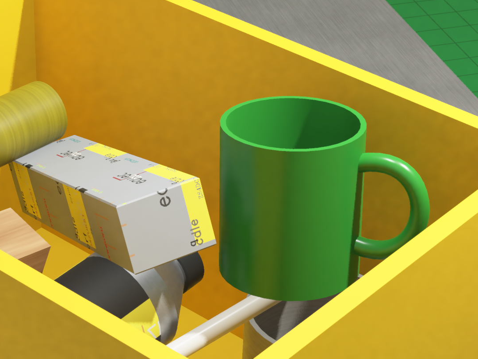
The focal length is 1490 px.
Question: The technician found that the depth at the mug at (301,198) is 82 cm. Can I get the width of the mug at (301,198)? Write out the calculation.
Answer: Depth = 82.0 cm (your figure)
Endpoints: (219, 198), (428, 199)
Span in the image = √((428 − 219)² + (199 − 198)²) = 209 px
True span = depth × span in the image / focal length = 82.0 × 209 / 1490 = 11.5 cm
